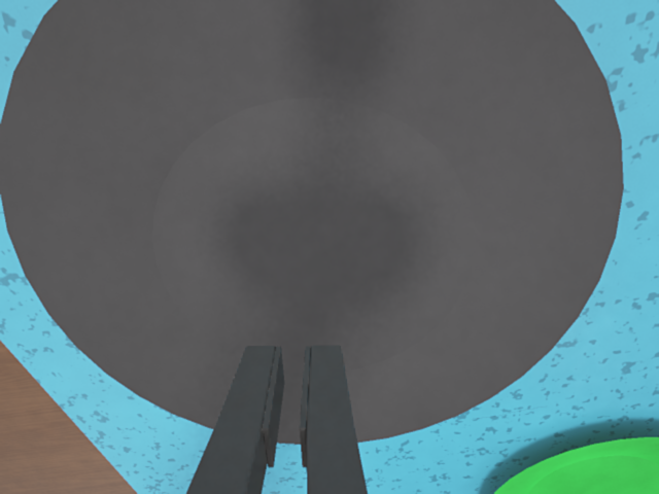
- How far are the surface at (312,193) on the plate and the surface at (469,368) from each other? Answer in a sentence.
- The straight-line distance between the surface at (312,193) on the plate and the surface at (469,368) is 5.2 inches.
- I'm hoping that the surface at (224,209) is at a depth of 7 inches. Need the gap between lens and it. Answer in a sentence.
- The camera sees the surface at (224,209) at a depth of 6.4 inches.
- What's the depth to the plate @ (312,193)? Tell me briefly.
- The camera depth at the plate @ (312,193) is 6.3 inches.
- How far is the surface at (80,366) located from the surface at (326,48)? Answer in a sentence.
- The surface at (80,366) and the surface at (326,48) are 8.7 inches apart.
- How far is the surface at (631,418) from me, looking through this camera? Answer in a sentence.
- The z-distance from the camera to the surface at (631,418) is 9.7 inches.
